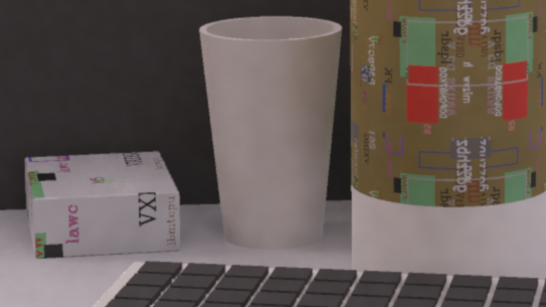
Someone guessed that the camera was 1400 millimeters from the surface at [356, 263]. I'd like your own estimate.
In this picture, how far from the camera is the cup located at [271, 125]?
Approx. 1022 millimeters
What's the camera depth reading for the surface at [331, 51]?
Approx. 1027 millimeters
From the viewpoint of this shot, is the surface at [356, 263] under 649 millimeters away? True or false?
False
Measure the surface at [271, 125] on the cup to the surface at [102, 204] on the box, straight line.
Approx. 87 millimeters
